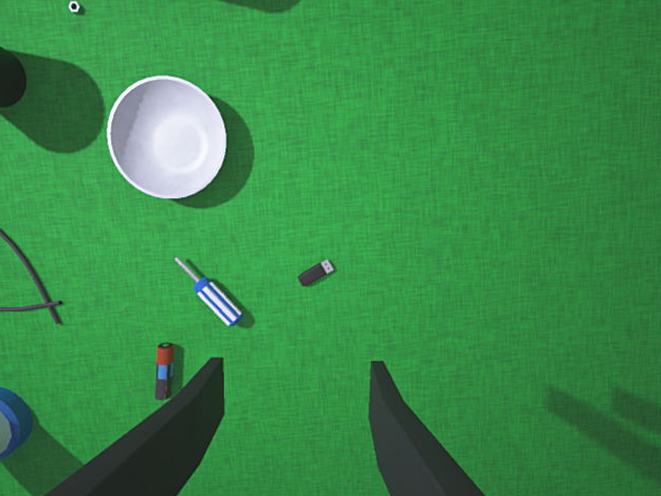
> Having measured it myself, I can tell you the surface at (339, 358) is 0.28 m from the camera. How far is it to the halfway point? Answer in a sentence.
Going by the figure you gave, it's 0.14 m.
